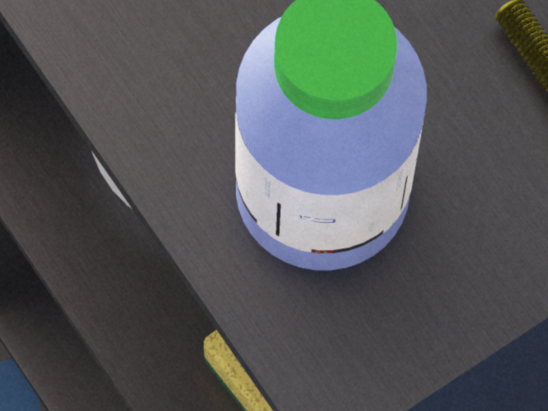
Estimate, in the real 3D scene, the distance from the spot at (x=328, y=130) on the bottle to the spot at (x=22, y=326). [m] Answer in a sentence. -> The 3D distance between the spot at (x=328, y=130) on the bottle and the spot at (x=22, y=326) comes to 0.662 m.
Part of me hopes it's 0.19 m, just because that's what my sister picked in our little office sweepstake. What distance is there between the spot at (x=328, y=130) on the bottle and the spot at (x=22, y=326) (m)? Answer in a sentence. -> In the real scene, the spot at (x=328, y=130) on the bottle and the spot at (x=22, y=326) are separated by 0.662 m, point to point.
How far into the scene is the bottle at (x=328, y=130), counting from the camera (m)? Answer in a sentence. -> The bottle at (x=328, y=130) has a depth from the camera of 0.693 m.
